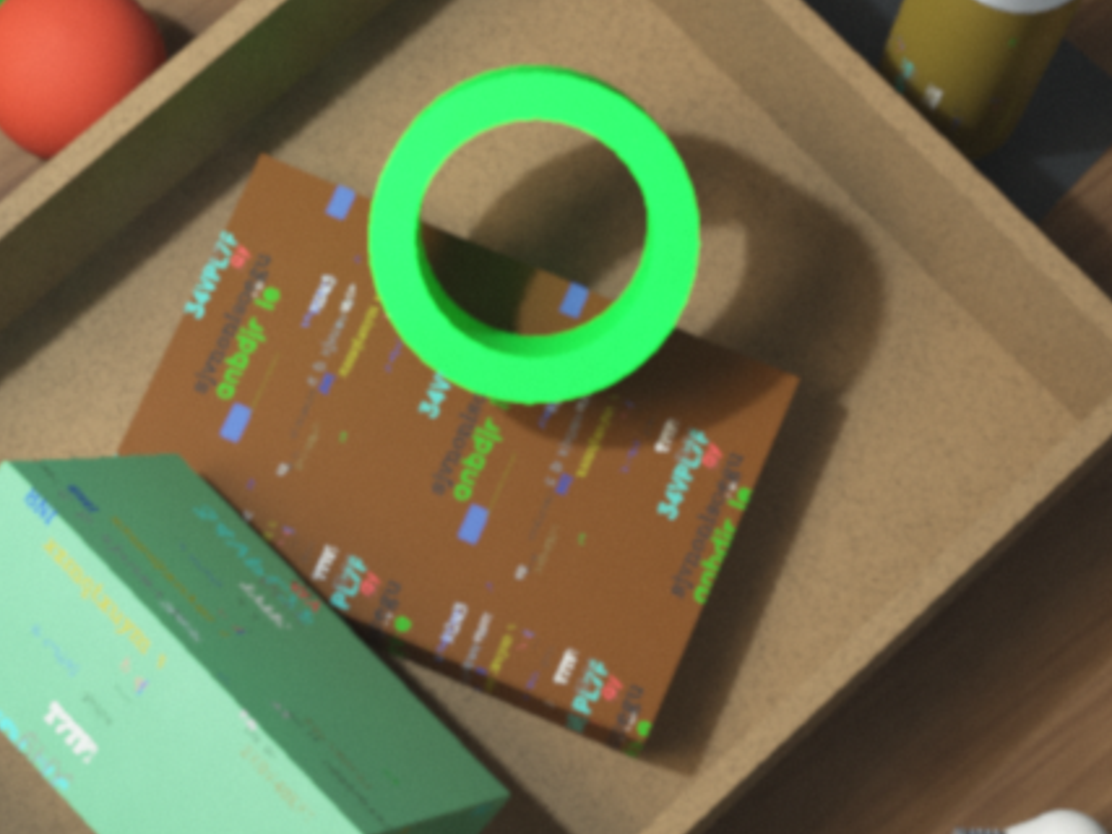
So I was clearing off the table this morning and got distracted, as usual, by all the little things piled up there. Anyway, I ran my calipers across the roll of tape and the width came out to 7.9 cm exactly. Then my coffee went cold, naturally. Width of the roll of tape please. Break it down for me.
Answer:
True size = 7.9 cm (given)
Answer: 7.9 cm
